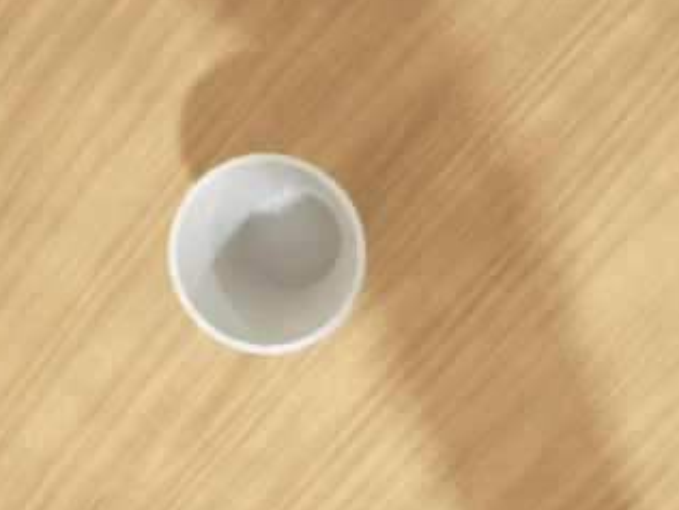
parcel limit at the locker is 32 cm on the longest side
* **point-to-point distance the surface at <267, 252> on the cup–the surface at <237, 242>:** 1.8 cm
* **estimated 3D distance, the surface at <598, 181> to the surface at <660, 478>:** 16 cm
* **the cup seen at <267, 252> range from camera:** 36.8 cm
